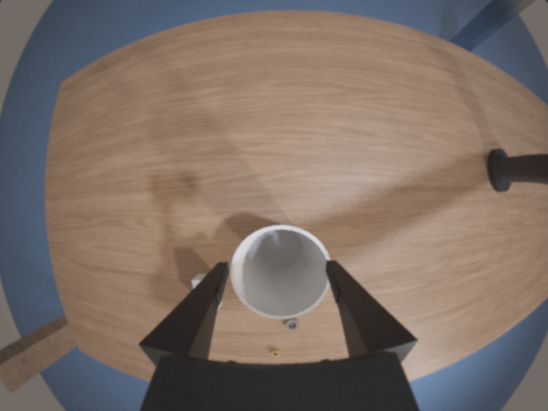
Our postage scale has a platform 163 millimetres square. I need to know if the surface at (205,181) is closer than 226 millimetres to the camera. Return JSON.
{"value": false}

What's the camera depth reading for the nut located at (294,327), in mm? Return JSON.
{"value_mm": 281}

